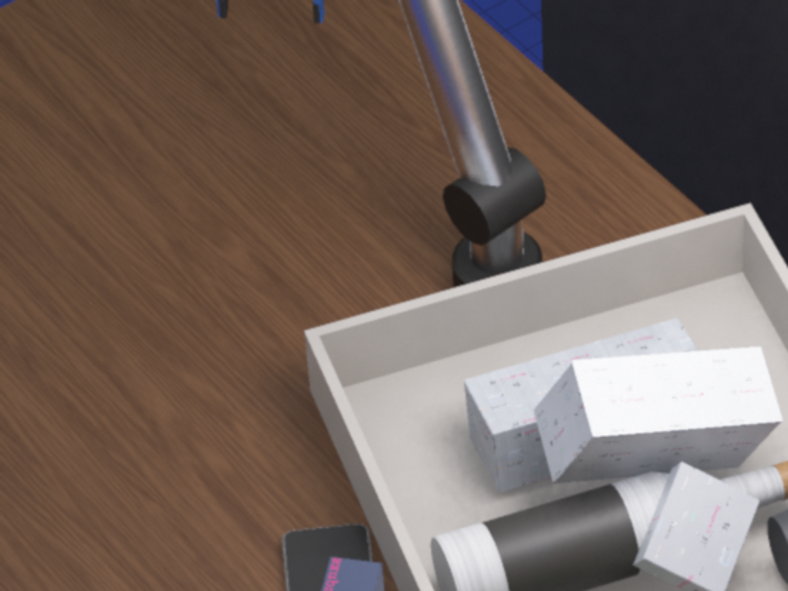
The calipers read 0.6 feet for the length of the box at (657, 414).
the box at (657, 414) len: 0.6 feet
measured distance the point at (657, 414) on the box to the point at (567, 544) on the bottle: 0.4 feet
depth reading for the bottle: 9.2 feet
